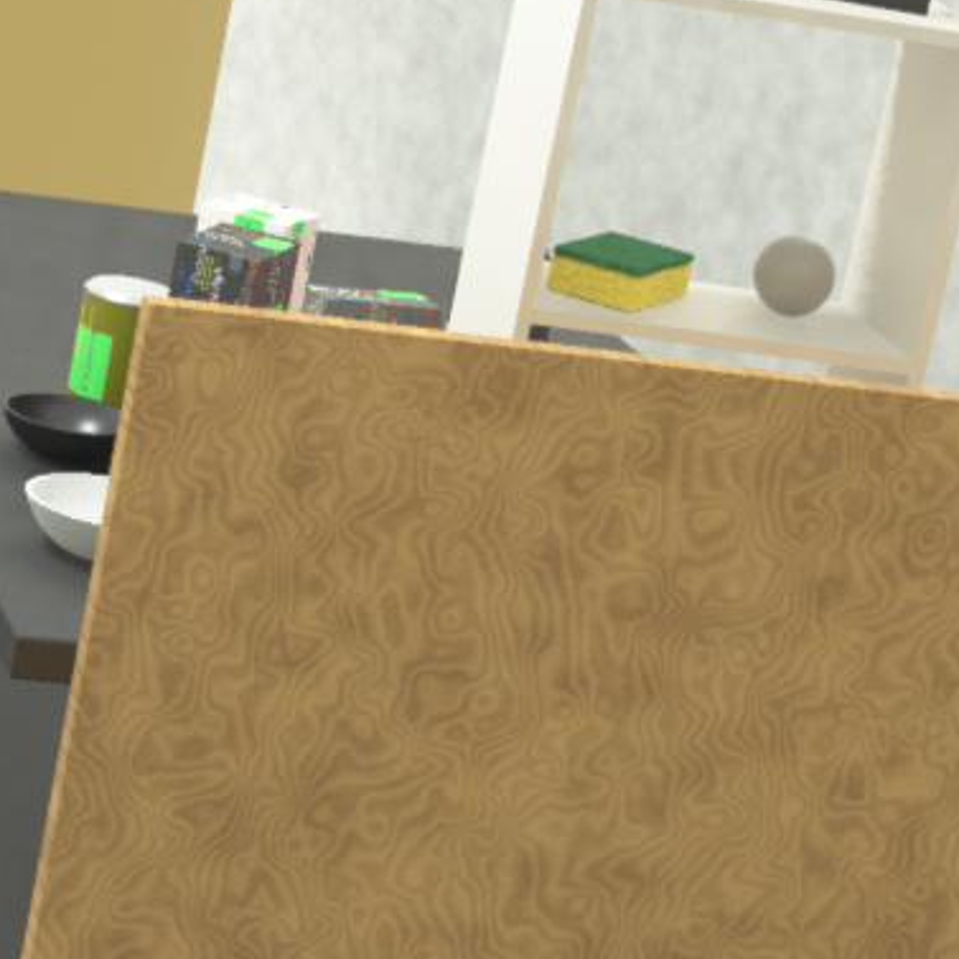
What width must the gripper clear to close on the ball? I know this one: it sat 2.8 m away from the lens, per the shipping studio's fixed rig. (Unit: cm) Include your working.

Distance from the camera ≈ 280.0 cm (your figure)
Opposite edges: (754, 274), (833, 274)
Size in the image = 833 - 754 = 79 px
Focal length ≈ 3990 px
Physical size = distance from the camera · size in the image / focal length = 280.0 · 79 / 3990 = 5.5 cm
